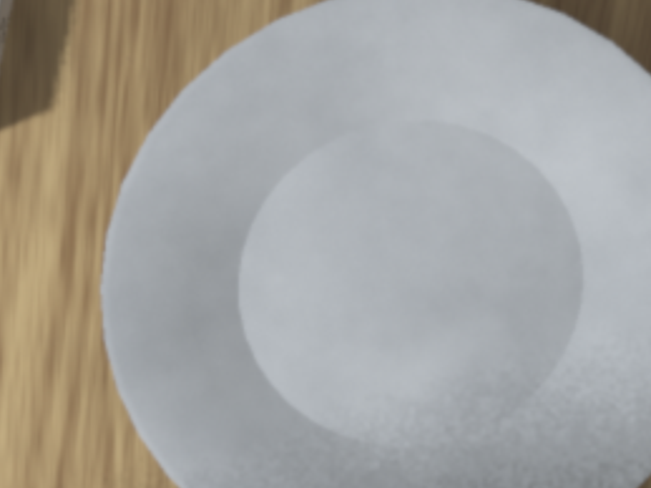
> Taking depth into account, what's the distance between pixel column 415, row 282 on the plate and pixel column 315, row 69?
86 mm.
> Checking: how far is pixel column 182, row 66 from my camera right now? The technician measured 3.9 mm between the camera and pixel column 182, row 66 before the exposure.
Roughly 371 mm. The 3.9 mm figure must have the wrong number or unit.
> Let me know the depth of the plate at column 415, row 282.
392 mm.
